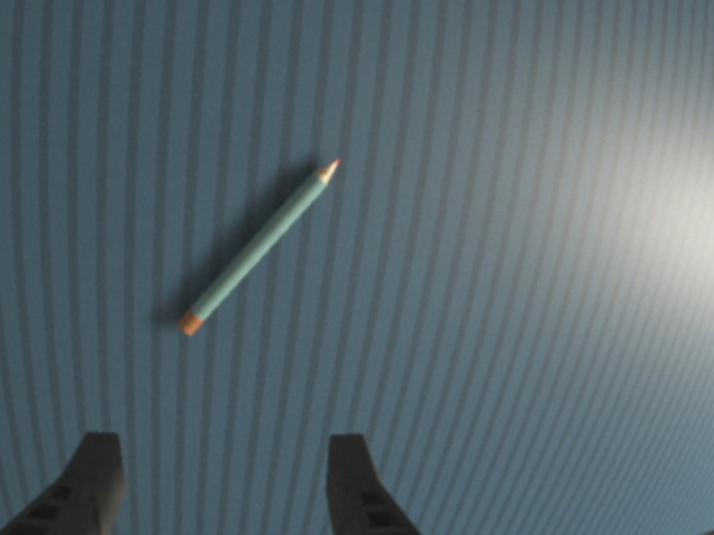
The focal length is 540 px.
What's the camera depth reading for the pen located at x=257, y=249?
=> 20.7 centimetres
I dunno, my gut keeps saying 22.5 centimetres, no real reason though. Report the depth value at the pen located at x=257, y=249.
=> 20.7 centimetres
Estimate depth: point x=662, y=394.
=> 32.1 centimetres
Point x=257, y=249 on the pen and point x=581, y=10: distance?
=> 18.4 centimetres
